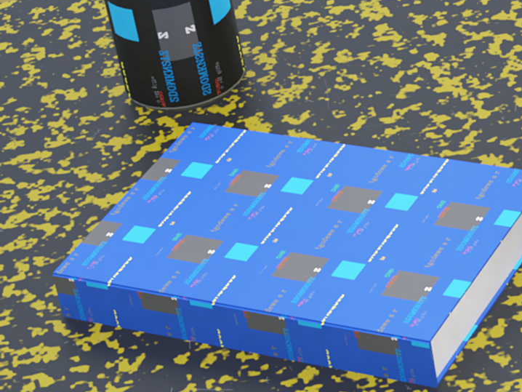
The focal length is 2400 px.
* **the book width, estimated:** 7.9 inches.
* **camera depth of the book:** 43.5 inches.
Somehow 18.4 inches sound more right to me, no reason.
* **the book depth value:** 43.5 inches.
